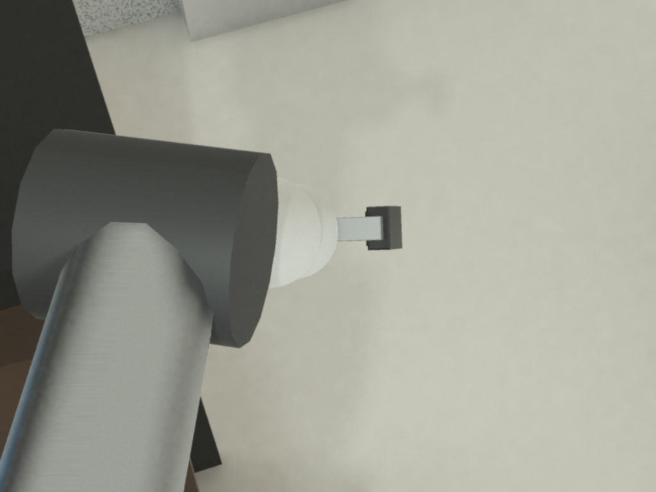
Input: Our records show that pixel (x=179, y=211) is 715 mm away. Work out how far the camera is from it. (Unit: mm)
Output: 715
